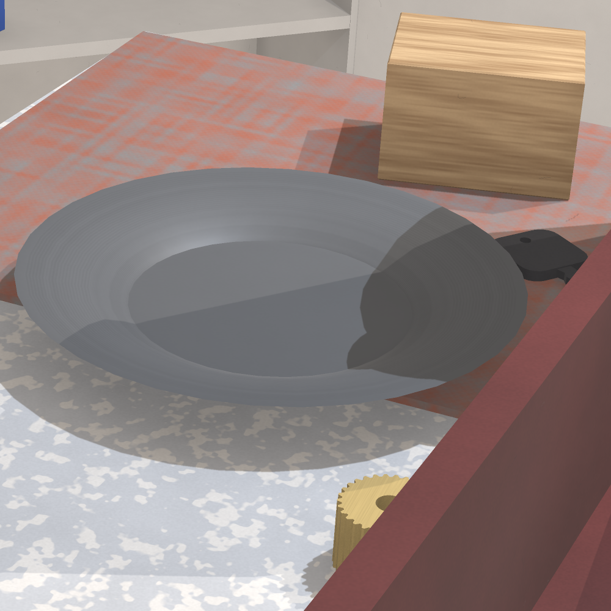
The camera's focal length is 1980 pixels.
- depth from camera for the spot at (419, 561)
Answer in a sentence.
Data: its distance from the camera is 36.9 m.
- I think there's been a mix-up: it looks like 36.9 cm, not 36.9 m.
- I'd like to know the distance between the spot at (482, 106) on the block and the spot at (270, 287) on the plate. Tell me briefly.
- 11.5 cm or so.
